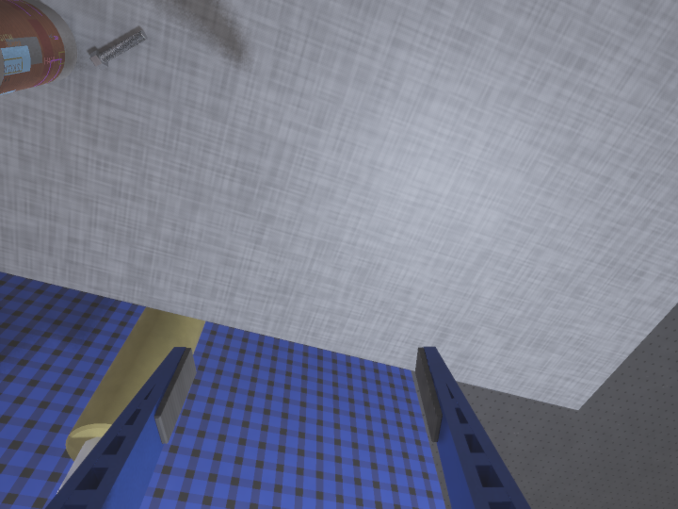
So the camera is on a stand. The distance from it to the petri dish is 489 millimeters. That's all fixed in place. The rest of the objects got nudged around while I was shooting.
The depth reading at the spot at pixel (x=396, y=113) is 295 millimeters.
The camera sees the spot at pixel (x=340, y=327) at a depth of 392 millimeters.
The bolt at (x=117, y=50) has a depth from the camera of 262 millimeters.
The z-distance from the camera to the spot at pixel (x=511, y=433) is 1484 millimeters.
